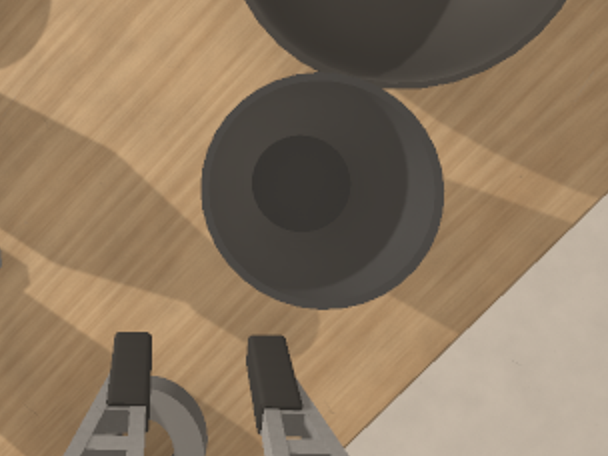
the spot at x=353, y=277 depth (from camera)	23 cm
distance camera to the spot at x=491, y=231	33 cm
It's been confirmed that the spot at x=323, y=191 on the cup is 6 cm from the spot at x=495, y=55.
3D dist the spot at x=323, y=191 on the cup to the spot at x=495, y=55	6 cm
